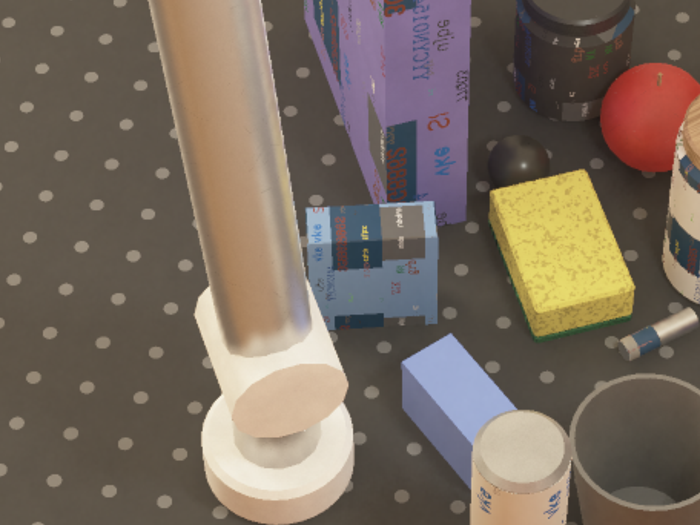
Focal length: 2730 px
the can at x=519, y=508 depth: 1.46 meters.
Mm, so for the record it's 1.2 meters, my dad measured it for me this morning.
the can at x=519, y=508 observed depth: 1.2 meters.
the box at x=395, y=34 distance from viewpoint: 1.28 meters.
